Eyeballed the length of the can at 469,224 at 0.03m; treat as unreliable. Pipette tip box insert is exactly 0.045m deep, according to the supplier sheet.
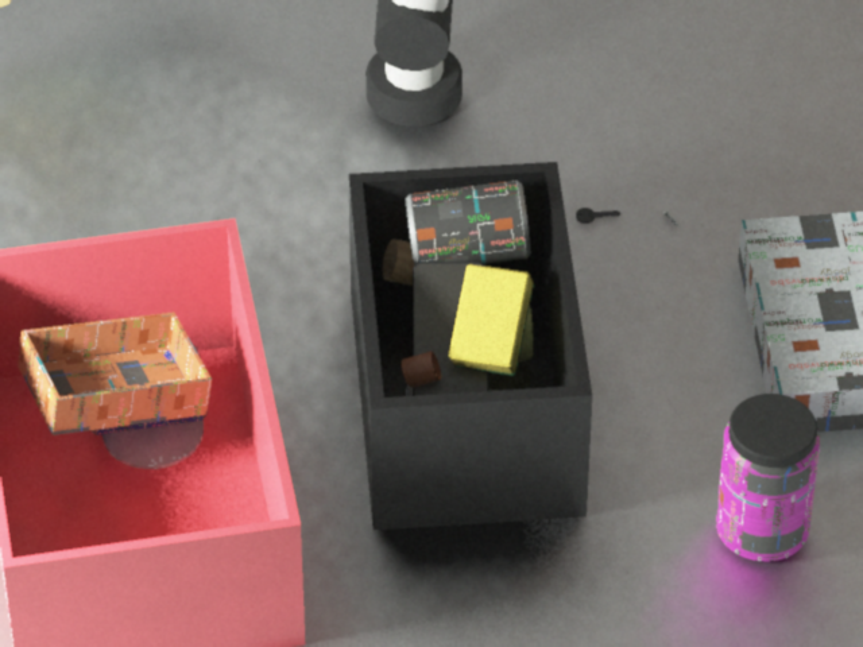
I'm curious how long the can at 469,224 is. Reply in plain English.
It's about 0.11m long.
